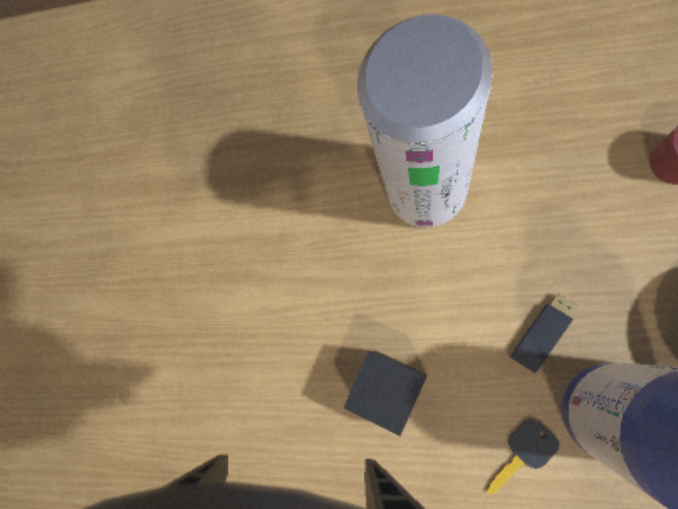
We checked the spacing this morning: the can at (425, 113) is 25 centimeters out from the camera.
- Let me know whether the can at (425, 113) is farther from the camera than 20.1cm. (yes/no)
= yes
